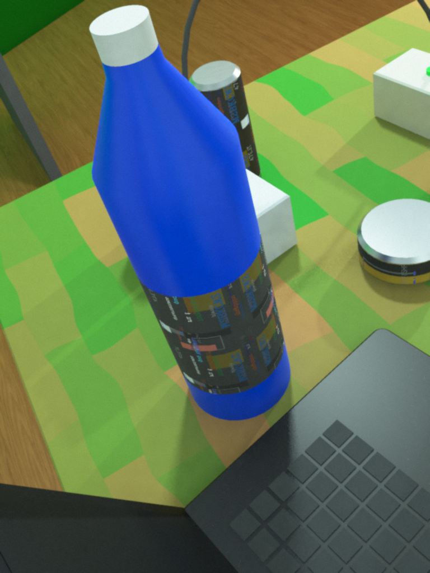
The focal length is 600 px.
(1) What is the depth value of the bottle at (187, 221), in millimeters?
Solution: The camera sees the bottle at (187, 221) at a depth of 328 millimeters.
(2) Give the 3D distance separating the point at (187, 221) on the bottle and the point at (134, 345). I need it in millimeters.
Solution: The distance from the point at (187, 221) on the bottle to the point at (134, 345) is 257 millimeters.
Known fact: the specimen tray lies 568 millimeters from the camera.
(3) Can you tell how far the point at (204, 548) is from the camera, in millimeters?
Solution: The range from the camera to the point at (204, 548) is 391 millimeters.
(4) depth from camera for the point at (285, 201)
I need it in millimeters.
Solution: The camera depth at the point at (285, 201) is 558 millimeters.
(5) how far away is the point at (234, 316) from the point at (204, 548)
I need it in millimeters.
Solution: The straight-line distance between the point at (204, 548) and the point at (234, 316) is 153 millimeters.
